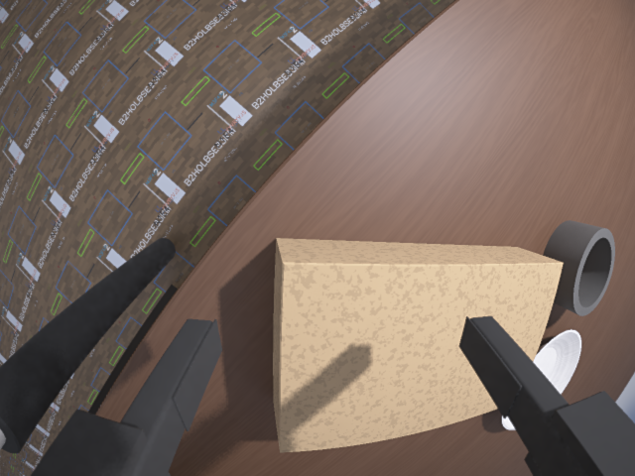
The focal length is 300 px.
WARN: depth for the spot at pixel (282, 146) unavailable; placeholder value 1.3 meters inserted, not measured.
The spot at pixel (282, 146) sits 1.01 meters from the camera.
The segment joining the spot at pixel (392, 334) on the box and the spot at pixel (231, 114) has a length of 0.99 meters.
